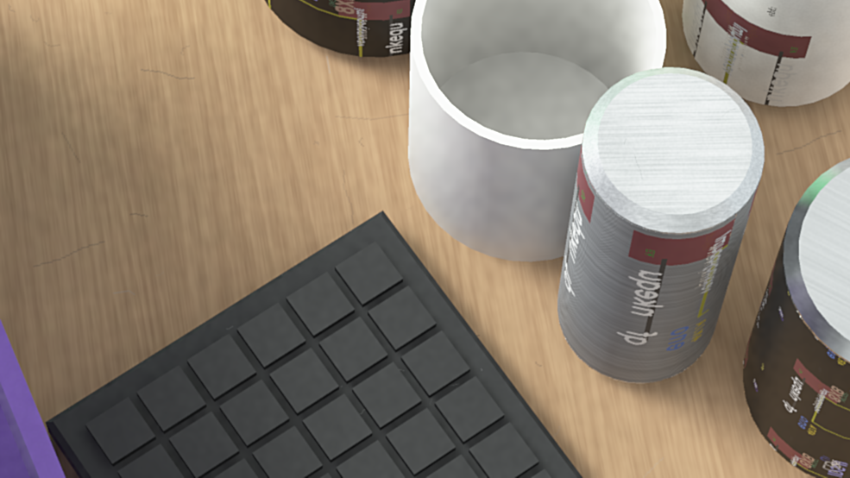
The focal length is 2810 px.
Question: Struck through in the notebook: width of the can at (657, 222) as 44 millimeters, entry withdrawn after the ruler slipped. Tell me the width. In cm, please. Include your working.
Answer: Distance ~ 83.7 cm
Edge pixels: (572, 206), (740, 244)
Size in pixels = sqrt((740 - 572)**2 + (244 - 206)**2) = 172 px
True size = distance * size in pixels / focal length = 83.7 * 172 / 2810 = 5.1 cm
